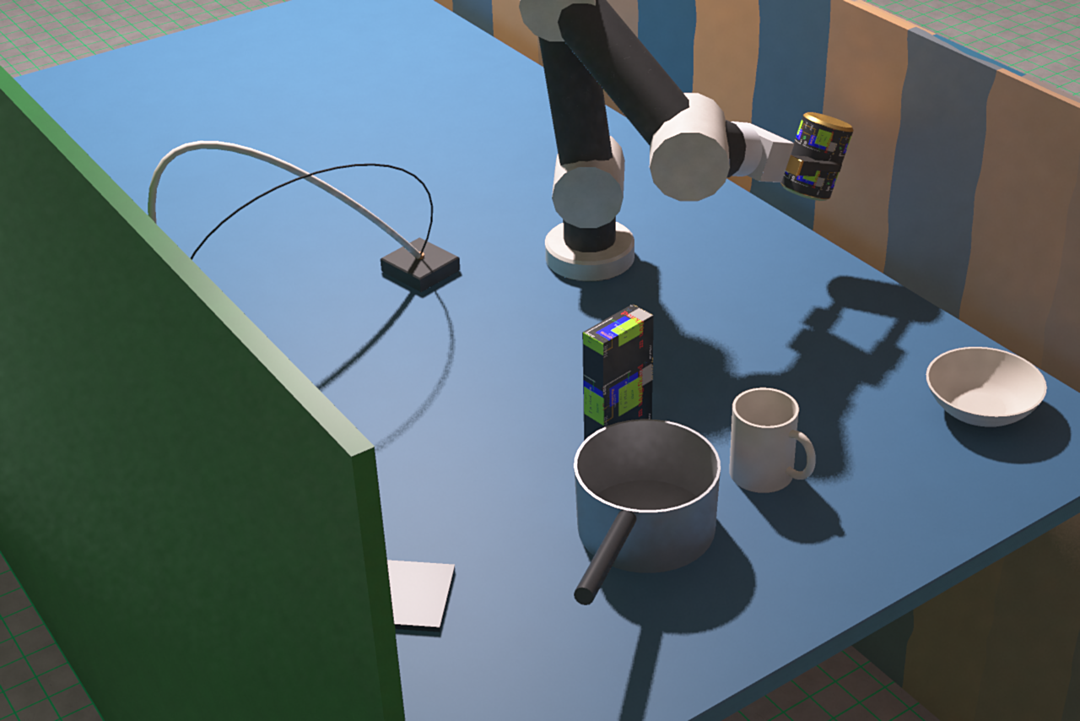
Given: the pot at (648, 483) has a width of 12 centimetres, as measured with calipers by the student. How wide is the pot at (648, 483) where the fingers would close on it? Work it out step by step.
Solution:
Actual span ≈ 12.0 cm (as stated)
No estimate is needed, so the answer is 12.0 cm.
